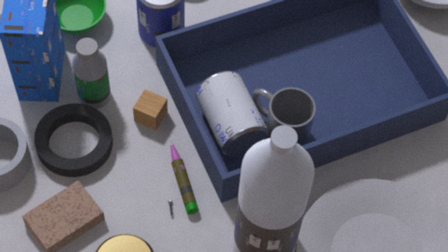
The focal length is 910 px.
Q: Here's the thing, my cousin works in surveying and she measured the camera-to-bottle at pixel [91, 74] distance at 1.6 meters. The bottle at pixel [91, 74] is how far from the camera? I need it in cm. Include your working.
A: Depth ≈ 160.0 cm, as given
No estimate is needed, so the answer is 160.0 cm.
